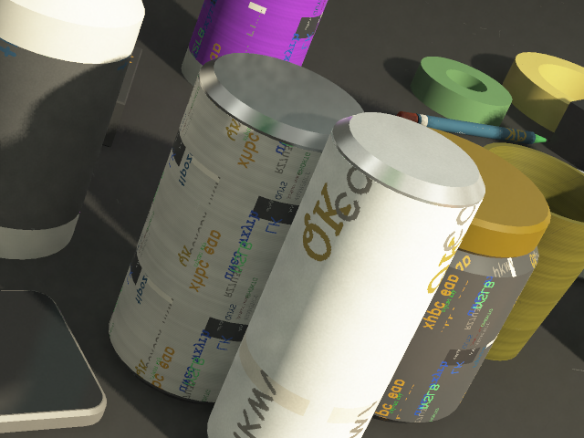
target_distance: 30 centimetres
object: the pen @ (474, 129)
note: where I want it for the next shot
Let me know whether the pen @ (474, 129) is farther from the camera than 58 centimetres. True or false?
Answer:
true
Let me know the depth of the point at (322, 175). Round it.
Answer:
37 centimetres
